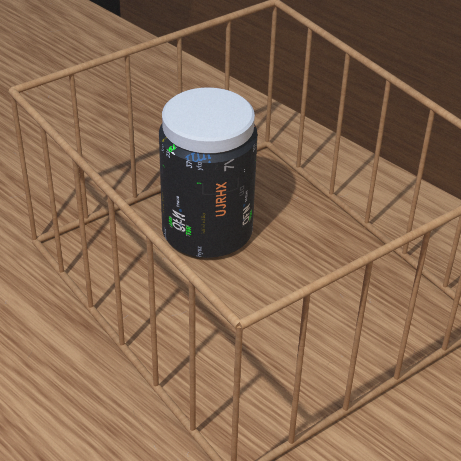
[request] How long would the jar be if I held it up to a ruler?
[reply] 139 mm
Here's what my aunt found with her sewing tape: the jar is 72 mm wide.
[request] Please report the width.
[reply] 72 mm
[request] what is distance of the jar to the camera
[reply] 690 mm
